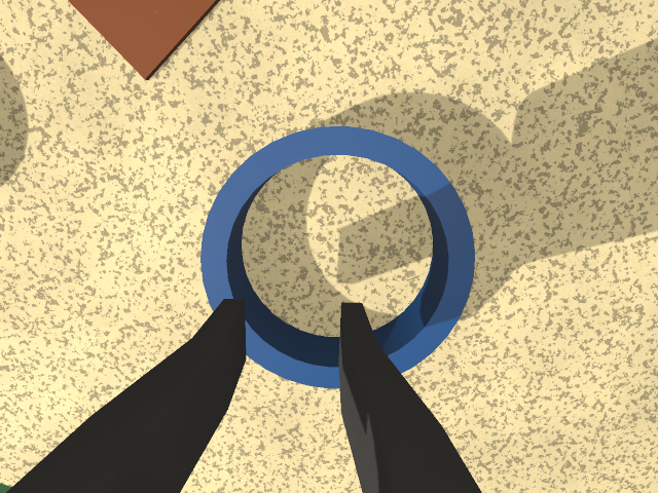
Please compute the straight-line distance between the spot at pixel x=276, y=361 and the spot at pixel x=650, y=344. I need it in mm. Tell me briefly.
Somewhere around 155 millimetres.
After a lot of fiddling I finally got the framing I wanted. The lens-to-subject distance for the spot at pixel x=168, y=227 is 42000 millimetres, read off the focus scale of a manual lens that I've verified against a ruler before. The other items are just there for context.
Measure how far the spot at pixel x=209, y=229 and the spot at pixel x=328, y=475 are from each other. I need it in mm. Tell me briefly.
130 millimetres or so.
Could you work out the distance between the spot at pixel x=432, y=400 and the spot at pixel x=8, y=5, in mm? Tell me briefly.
Somewhere around 221 millimetres.
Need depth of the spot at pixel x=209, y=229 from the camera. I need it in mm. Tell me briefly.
Roughly 142 millimetres.
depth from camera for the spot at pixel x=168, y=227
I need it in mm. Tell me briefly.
Roughly 166 millimetres. The 42000 millimetres figure must have the wrong number or unit.
